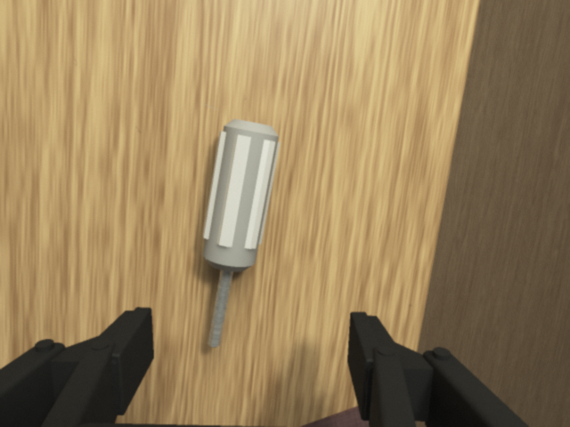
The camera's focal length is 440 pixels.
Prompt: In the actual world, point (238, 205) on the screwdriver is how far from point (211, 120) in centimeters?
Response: 3.6 centimetres

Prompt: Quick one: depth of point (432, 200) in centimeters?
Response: 18.8 centimetres

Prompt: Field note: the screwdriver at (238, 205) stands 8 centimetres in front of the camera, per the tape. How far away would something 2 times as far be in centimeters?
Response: 16 centimetres

